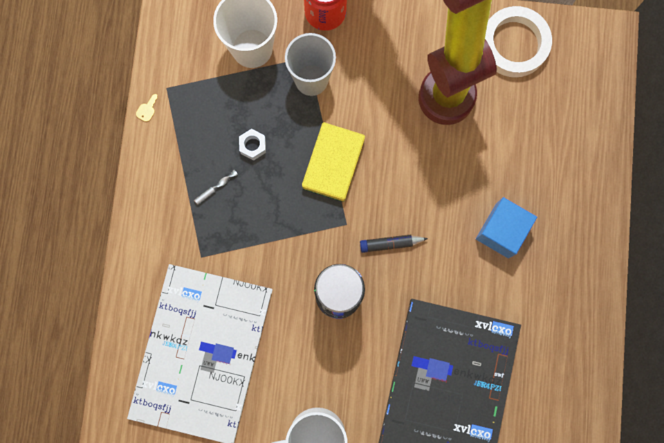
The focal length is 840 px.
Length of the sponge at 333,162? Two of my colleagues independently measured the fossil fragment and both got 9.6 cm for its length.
10.8 cm
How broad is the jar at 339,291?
6.7 cm
